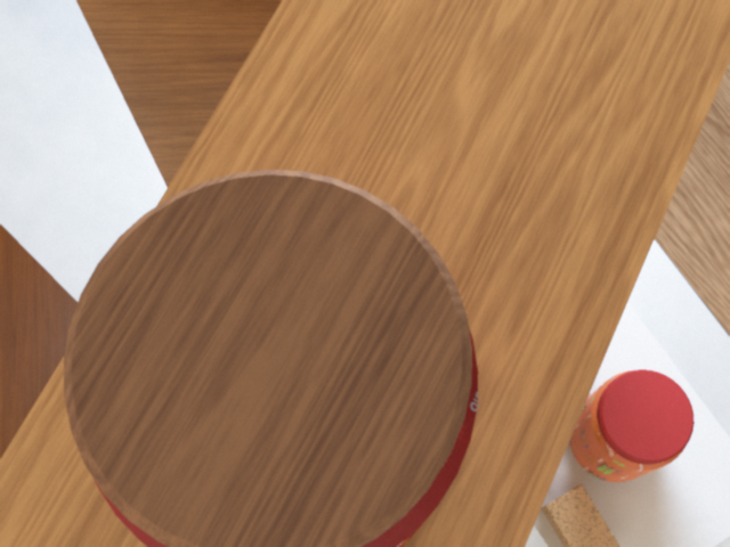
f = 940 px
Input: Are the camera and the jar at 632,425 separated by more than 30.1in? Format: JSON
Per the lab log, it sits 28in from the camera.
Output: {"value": false}
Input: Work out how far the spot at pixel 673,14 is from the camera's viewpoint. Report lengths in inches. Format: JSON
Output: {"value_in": 12.4}
